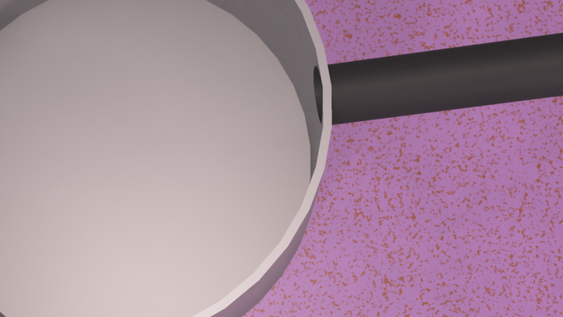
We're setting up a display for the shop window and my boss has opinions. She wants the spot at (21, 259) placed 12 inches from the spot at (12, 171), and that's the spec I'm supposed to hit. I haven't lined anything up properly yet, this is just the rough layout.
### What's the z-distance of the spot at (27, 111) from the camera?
About 20.1 inches

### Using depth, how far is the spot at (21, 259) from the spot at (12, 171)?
About 1.5 inches

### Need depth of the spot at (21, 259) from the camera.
About 19.5 inches

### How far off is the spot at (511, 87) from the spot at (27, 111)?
About 8.3 inches

